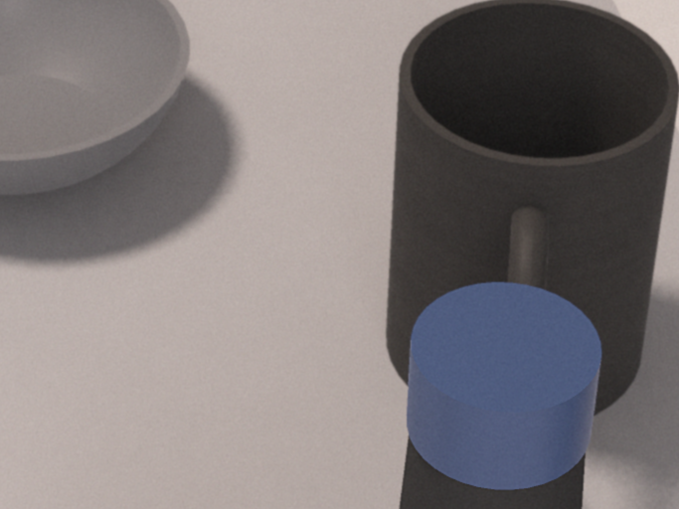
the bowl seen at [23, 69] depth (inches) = 32.2
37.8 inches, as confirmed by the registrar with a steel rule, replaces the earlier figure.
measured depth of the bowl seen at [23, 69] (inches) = 37.8
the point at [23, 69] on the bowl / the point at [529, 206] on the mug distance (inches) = 10.8
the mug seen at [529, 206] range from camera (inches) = 30
